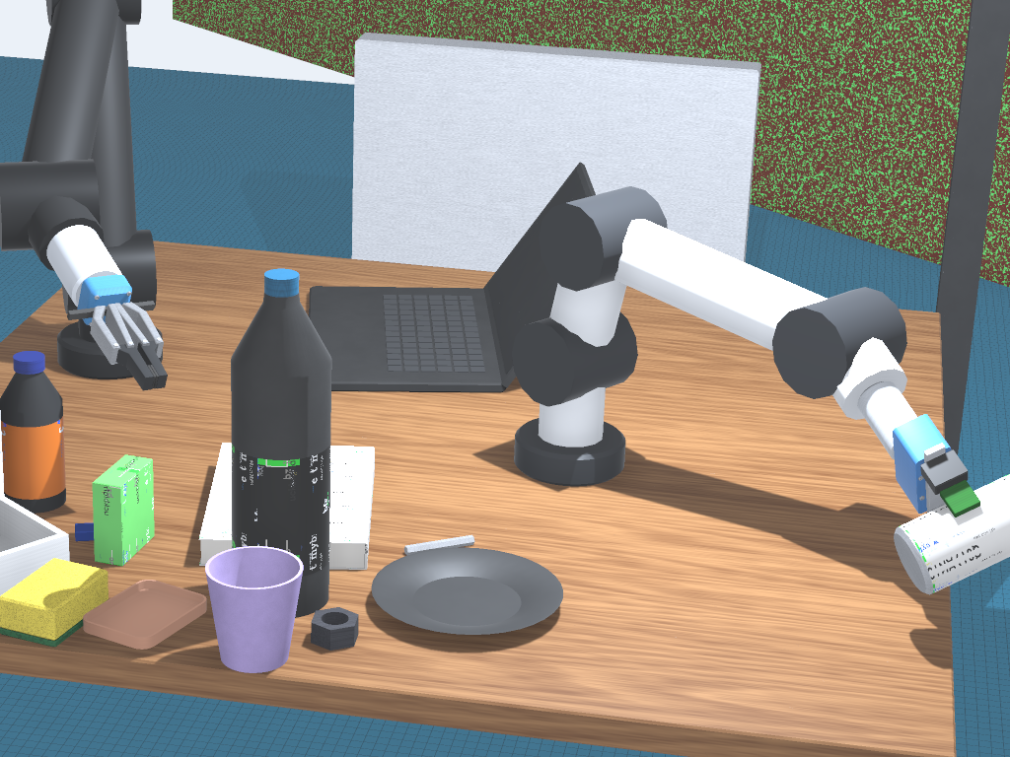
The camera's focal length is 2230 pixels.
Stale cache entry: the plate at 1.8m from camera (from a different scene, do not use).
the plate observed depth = 2.05m
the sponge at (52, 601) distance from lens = 1.93m
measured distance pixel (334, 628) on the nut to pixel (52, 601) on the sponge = 0.25m
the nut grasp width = 0.04m
